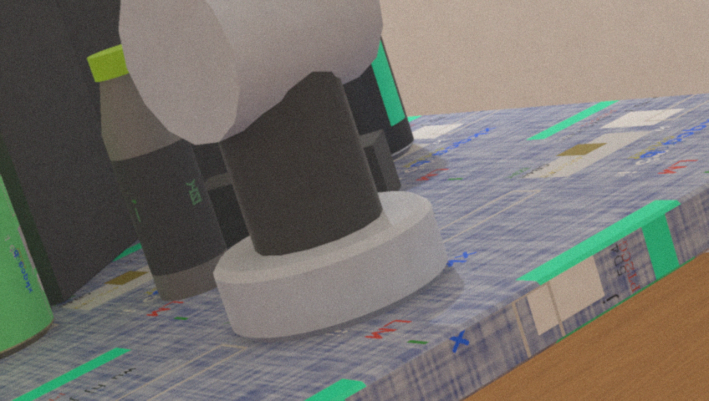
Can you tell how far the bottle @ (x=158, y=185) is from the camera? 869 millimeters
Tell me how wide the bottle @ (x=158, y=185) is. 42 millimeters
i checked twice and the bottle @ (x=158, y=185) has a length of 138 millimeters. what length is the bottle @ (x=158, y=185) 138 millimeters
